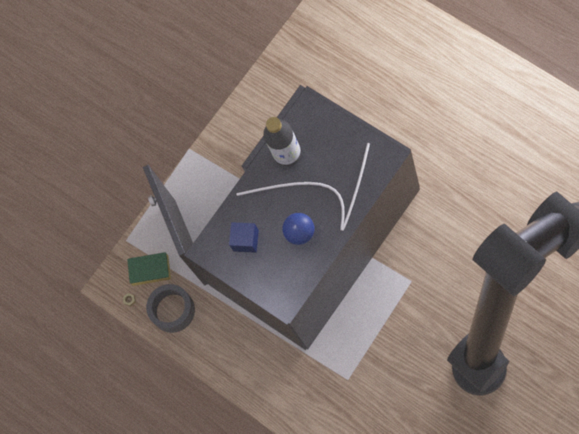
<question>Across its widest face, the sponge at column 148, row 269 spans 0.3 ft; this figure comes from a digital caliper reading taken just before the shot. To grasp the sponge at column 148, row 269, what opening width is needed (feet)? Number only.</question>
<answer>0.3</answer>
